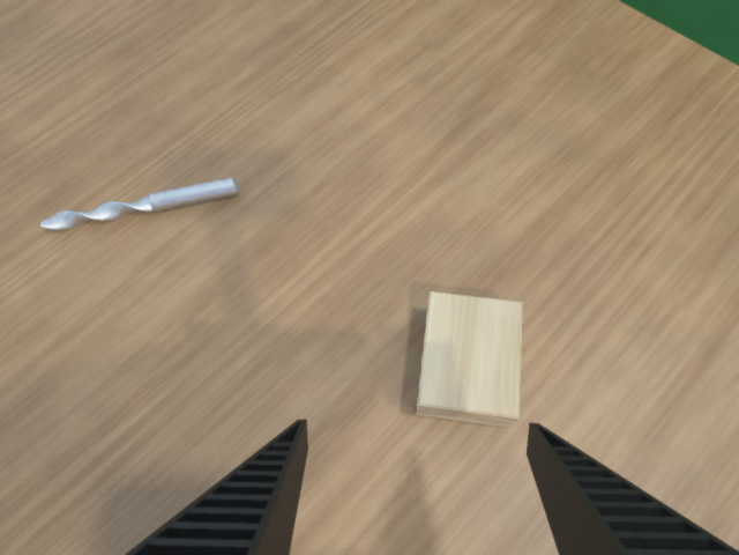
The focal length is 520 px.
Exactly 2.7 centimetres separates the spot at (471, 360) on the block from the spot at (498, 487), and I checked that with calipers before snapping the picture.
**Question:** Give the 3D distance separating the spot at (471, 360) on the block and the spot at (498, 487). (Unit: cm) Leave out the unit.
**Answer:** 2.7

